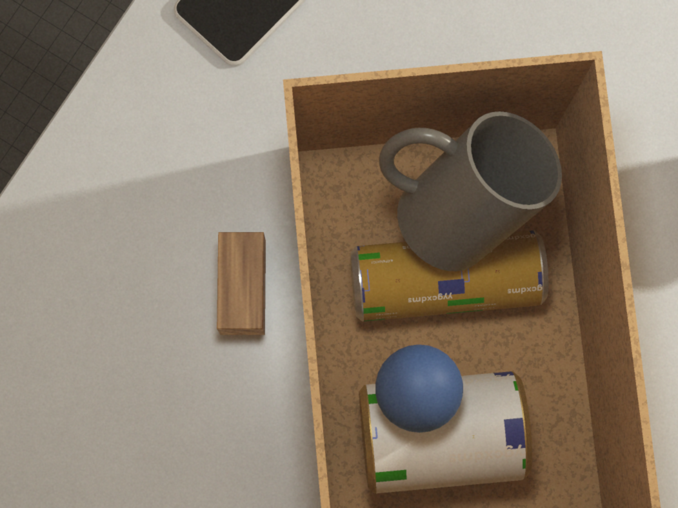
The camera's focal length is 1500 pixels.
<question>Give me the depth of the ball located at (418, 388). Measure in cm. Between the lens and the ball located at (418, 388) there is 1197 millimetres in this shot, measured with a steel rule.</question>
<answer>119.7 centimetres.</answer>
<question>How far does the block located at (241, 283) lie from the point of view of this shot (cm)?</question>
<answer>133 centimetres.</answer>
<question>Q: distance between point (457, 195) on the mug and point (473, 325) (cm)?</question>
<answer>19.5 centimetres.</answer>
